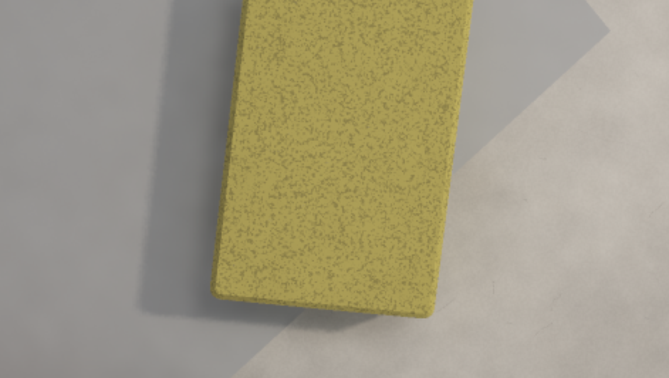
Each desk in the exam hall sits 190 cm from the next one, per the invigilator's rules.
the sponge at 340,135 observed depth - 19.1 cm.
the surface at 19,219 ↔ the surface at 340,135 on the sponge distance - 10.9 cm.
